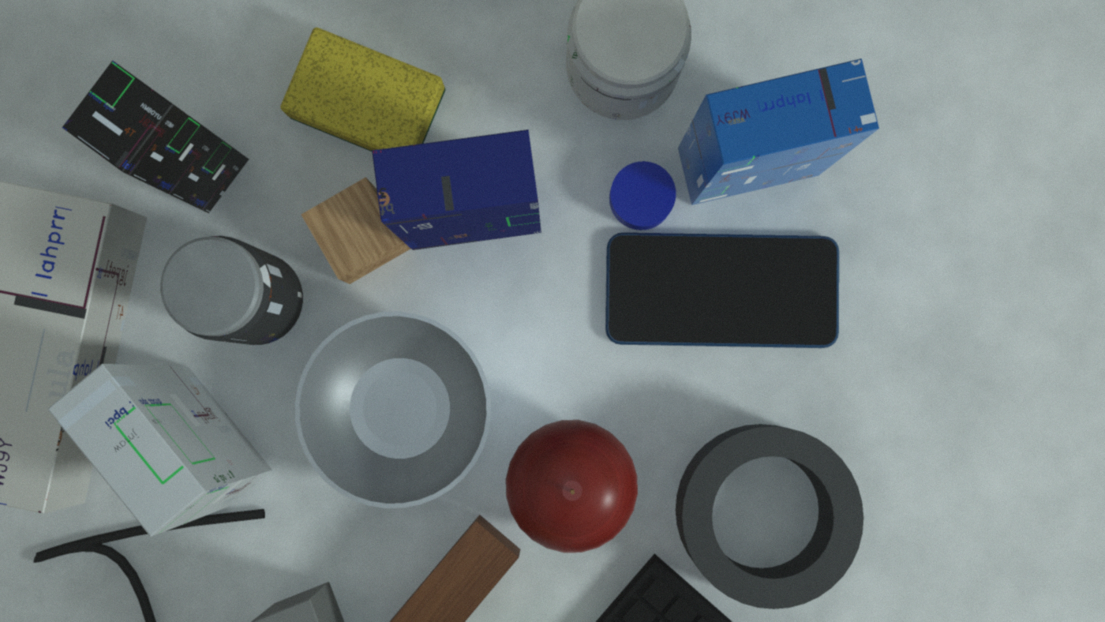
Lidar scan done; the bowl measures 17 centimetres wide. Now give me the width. 17 centimetres
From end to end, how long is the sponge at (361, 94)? It's 13 centimetres long.
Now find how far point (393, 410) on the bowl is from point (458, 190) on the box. It comes to 28 centimetres.
